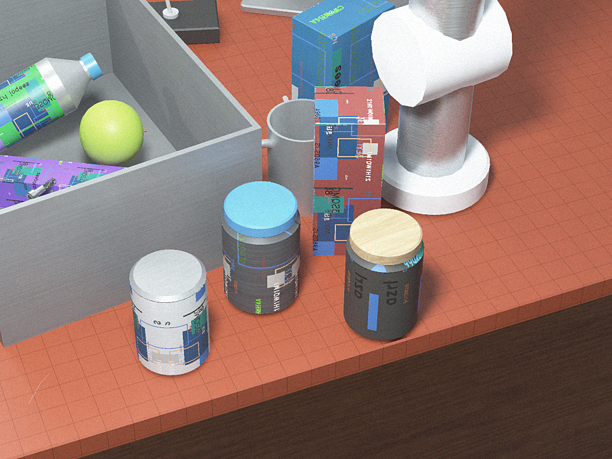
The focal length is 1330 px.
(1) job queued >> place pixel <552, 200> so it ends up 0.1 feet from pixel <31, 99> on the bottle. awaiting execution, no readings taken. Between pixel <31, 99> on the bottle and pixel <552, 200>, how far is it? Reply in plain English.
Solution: They're about 2 feet apart.
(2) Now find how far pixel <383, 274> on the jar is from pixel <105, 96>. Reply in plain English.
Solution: Close to 1.8 feet.
